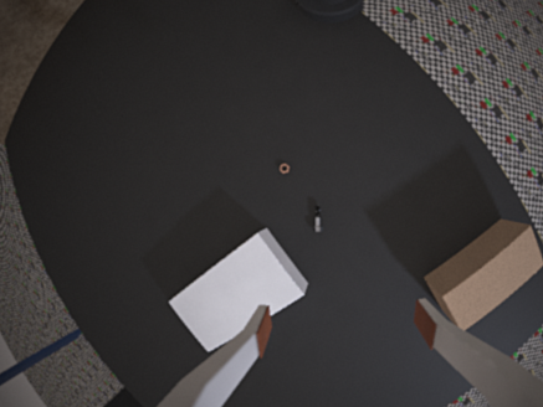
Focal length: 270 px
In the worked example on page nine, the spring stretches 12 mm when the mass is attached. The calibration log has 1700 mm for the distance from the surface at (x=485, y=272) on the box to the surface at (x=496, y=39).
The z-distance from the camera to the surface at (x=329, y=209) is 381 mm.
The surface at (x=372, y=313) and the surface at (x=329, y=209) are 179 mm apart.
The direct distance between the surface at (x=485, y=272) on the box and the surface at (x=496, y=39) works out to 1700 mm.
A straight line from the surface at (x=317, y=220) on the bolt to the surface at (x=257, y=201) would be 95 mm long.
